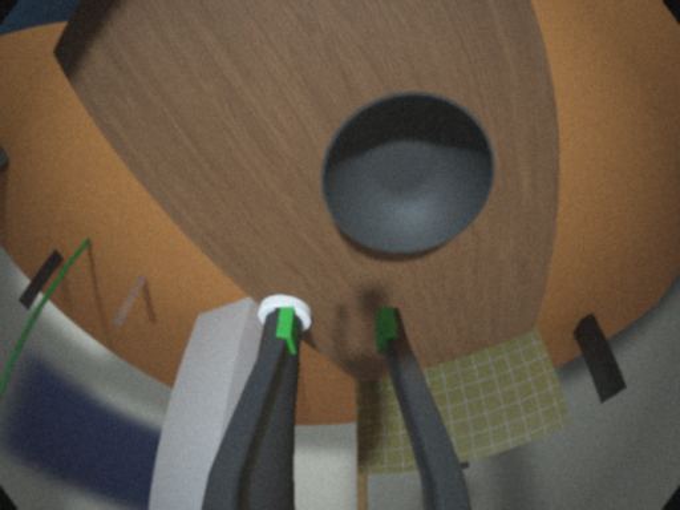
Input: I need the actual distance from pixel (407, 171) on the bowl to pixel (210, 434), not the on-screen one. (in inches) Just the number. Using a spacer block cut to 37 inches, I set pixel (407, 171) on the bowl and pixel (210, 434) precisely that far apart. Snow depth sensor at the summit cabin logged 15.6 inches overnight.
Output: 37
